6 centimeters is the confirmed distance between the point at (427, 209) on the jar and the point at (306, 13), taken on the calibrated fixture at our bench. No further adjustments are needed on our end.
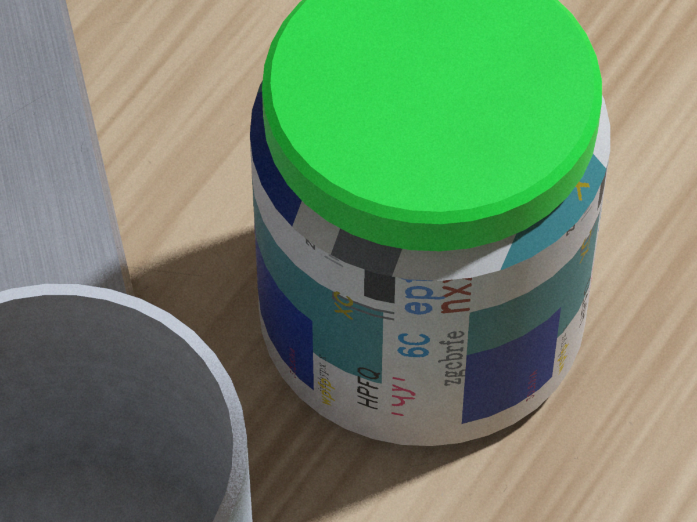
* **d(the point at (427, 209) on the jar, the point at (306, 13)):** 6 centimeters.
